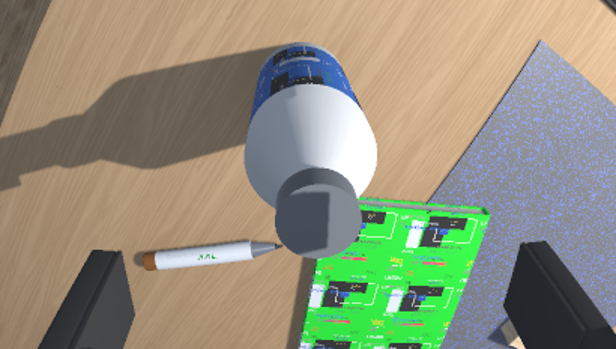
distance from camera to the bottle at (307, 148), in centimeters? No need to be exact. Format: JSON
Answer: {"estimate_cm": 19}
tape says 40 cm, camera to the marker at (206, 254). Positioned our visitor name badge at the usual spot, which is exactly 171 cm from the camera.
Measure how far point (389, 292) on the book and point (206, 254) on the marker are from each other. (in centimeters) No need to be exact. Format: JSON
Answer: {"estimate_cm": 16}
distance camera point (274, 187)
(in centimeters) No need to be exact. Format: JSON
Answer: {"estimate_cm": 21}
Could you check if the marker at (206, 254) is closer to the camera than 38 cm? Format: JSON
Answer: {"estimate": false}
